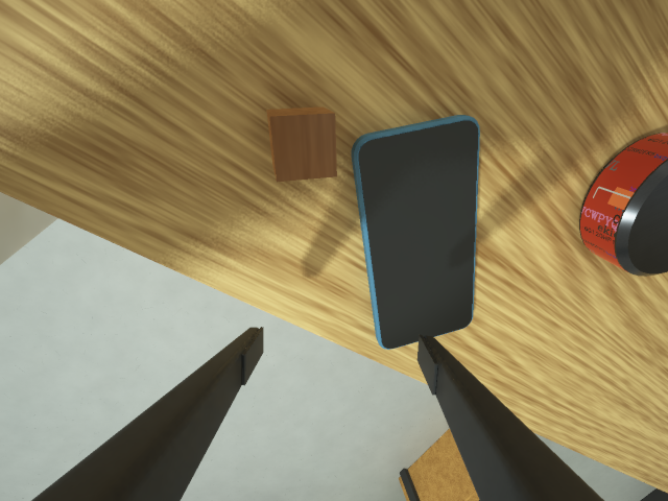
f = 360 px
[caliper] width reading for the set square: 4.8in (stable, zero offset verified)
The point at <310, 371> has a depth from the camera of 47.8in.
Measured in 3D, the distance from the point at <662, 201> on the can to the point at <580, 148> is 2in.
